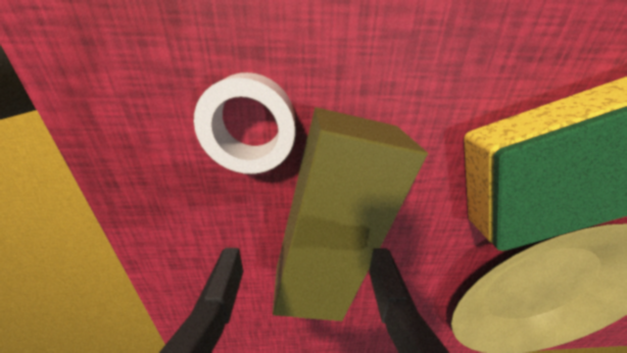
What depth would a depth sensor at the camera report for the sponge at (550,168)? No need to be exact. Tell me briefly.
Depth: 12 cm.
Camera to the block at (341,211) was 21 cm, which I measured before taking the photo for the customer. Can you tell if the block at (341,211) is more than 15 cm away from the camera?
yes
